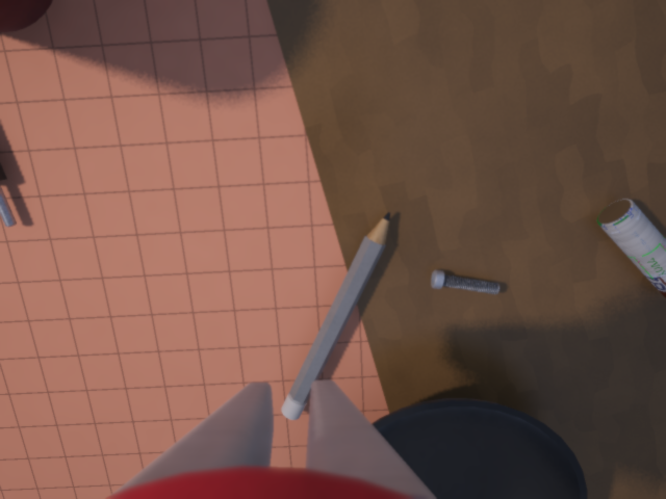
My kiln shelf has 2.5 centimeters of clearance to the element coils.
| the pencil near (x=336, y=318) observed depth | 20 centimeters |
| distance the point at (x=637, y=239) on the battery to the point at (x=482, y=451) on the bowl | 12 centimeters |
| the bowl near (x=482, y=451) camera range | 22 centimeters |
